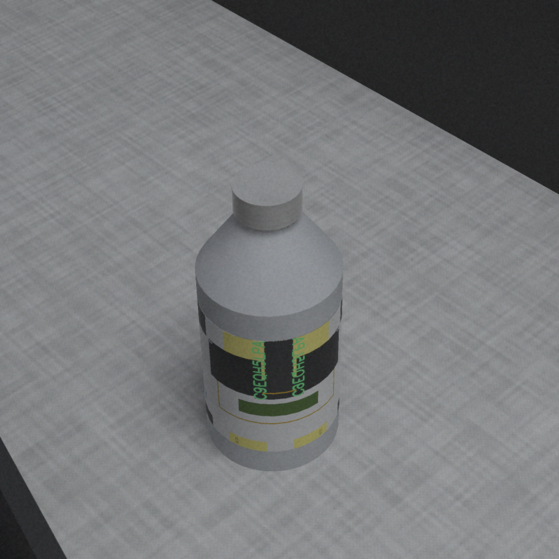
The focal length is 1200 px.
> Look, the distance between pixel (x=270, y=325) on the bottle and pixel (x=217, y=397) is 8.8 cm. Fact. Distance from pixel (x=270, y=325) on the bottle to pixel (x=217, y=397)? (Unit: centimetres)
8.8 cm
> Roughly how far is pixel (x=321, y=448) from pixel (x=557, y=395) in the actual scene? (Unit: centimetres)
17.3 cm
